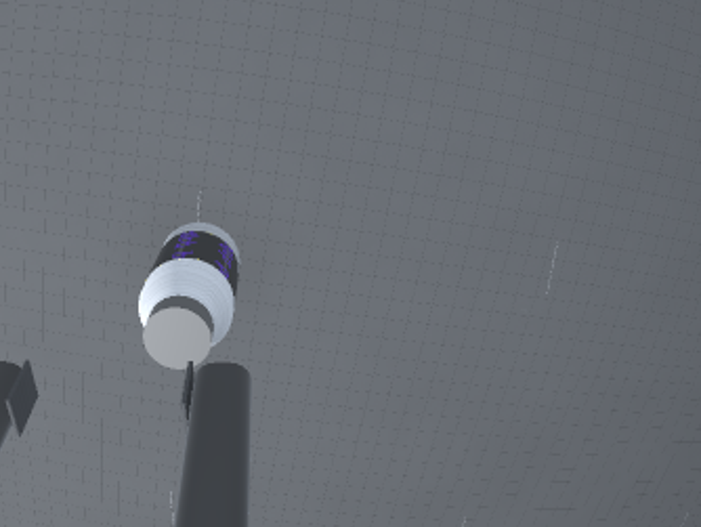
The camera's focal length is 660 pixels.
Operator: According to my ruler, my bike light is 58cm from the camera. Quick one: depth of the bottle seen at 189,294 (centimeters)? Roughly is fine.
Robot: 28cm
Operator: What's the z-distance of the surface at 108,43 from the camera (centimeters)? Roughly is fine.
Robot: 32cm
